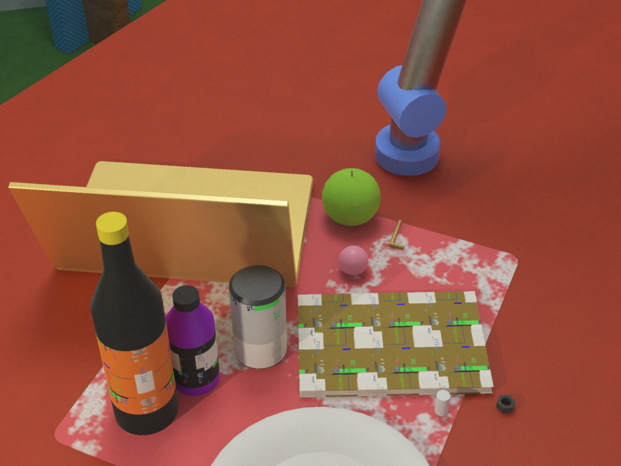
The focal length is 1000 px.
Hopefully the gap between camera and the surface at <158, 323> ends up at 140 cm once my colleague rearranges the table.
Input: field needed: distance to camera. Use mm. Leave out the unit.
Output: 1064
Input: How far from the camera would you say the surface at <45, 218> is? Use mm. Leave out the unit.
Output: 1238
